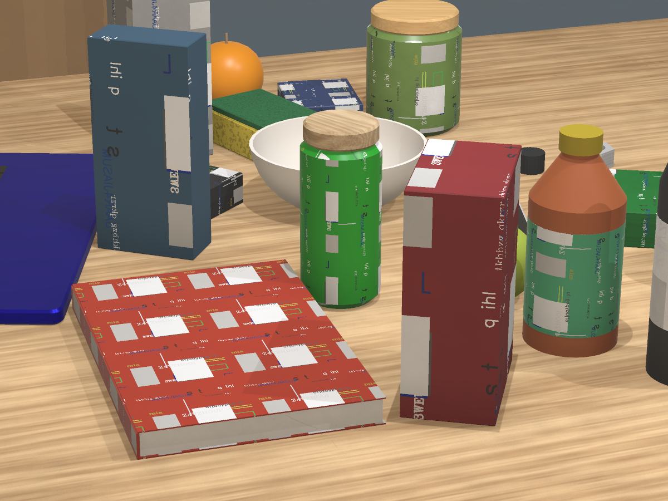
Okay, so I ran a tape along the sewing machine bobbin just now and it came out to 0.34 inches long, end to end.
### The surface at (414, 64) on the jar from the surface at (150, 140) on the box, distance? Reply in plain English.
Measured in 3D, the distance from the surface at (414, 64) on the jar to the surface at (150, 140) on the box is 14 inches.

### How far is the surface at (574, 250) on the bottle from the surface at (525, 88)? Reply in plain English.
In the real scene, the surface at (574, 250) on the bottle and the surface at (525, 88) are separated by 25 inches, point to point.

